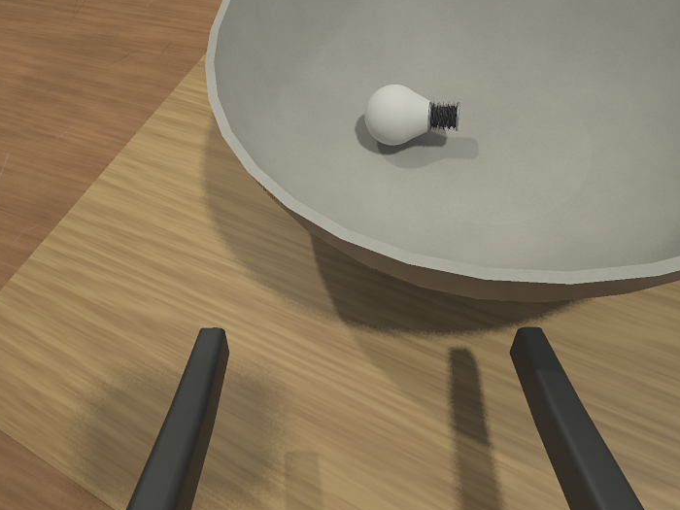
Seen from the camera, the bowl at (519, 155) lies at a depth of 203 millimeters.
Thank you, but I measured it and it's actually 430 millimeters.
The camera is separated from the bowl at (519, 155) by 430 millimeters.
